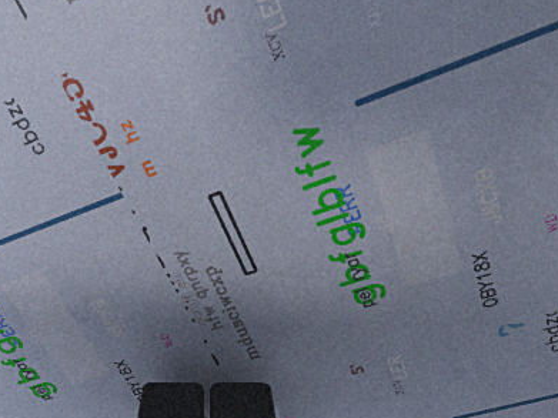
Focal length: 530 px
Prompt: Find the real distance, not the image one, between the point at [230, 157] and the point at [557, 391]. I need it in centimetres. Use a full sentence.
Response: The direct distance between the point at [230, 157] and the point at [557, 391] works out to 7.1 centimeters.

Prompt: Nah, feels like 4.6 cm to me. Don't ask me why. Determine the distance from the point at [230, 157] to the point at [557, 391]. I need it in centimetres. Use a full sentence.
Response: The distance from the point at [230, 157] to the point at [557, 391] is 7.1 centimeters.

